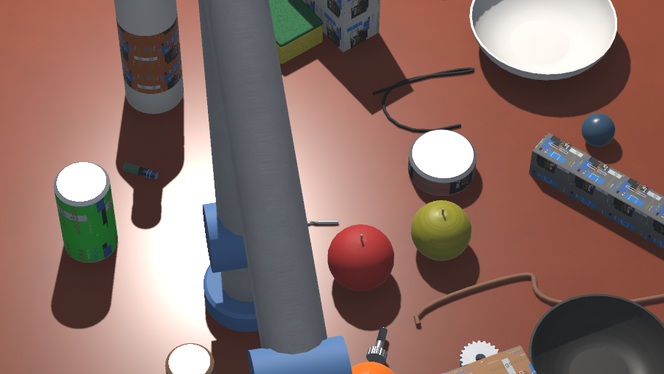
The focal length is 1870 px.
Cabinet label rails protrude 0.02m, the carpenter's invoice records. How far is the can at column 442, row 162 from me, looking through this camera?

2.33m

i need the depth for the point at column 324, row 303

2.24m

